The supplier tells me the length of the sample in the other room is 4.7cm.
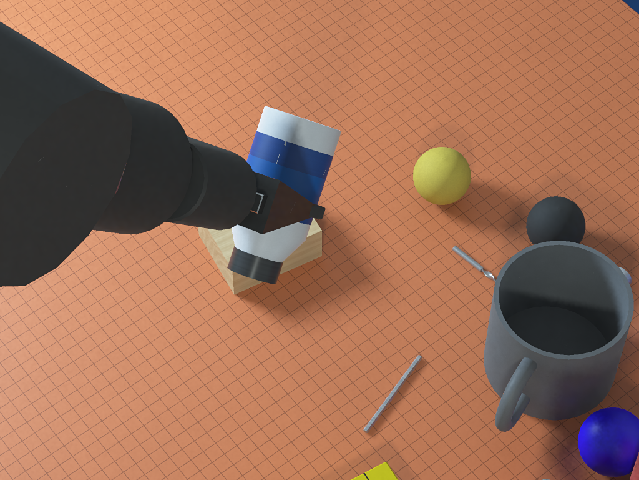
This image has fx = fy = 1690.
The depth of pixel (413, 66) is 124.1cm.
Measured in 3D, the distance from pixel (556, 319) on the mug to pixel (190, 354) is 24.2cm.
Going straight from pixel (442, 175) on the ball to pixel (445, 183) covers 0.6cm.
